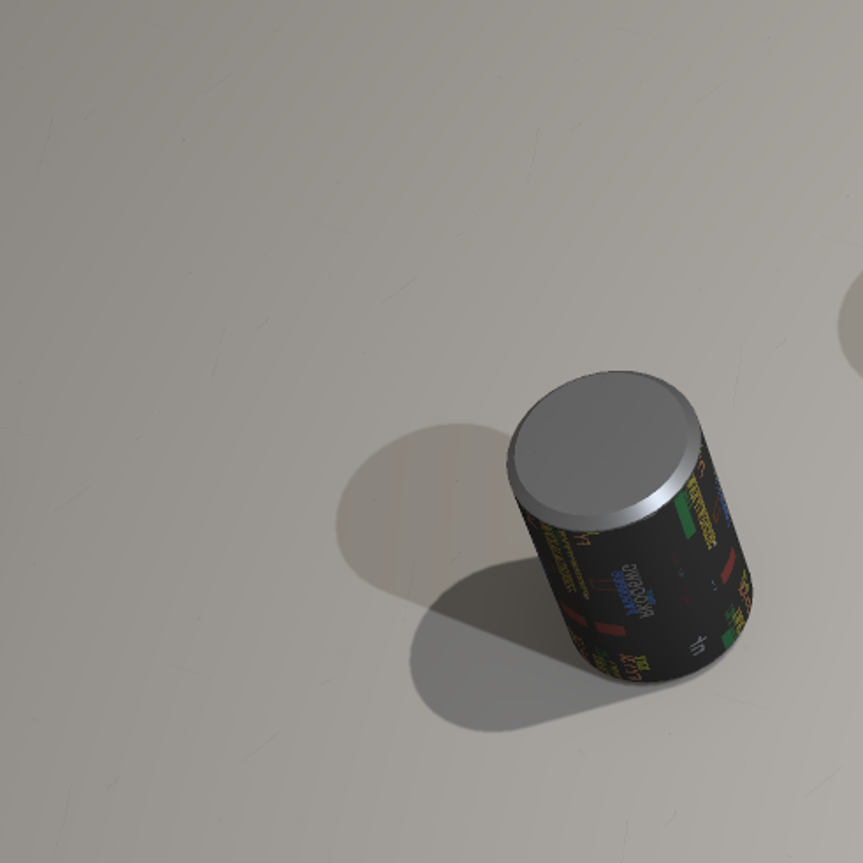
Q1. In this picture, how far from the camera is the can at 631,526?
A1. Approximately 1.55 metres.

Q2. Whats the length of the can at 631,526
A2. Approximately 0.13 metres.

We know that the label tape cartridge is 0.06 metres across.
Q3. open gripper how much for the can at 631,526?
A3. Approximately 0.07 metres.

